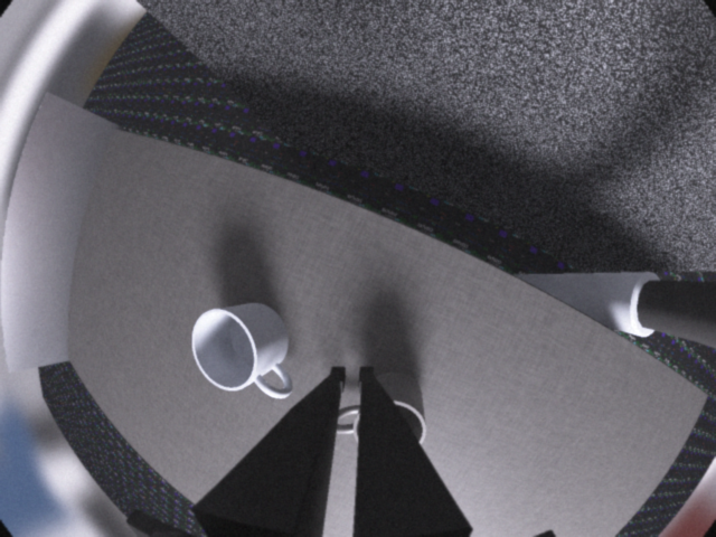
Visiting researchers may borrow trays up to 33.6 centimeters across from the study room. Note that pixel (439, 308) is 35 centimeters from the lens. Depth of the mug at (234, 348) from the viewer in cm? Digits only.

39.7

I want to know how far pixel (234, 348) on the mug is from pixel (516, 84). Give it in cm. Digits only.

69.9

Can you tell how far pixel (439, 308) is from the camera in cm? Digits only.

35

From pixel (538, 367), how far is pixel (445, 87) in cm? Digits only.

58.5

